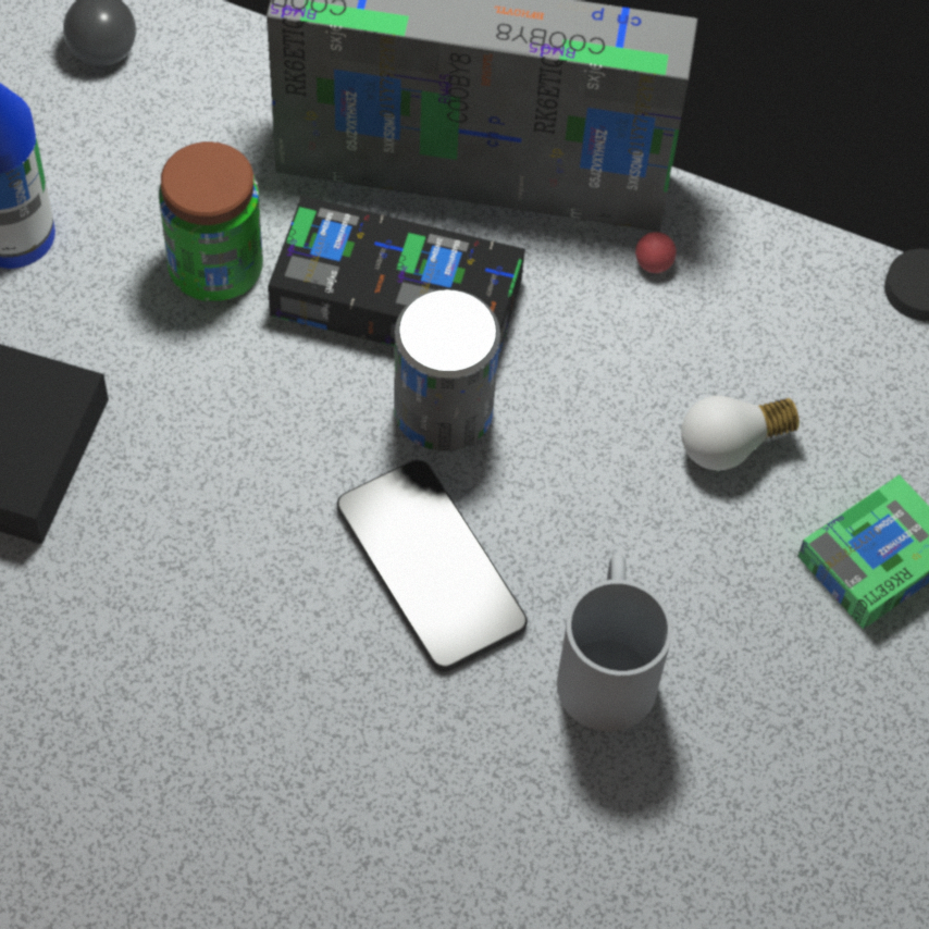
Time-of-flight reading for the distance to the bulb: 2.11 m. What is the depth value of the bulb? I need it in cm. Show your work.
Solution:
Distance from the camera: about 211.0 cm (as stated)
There's nothing to calculate: the depth is 211.0 cm.
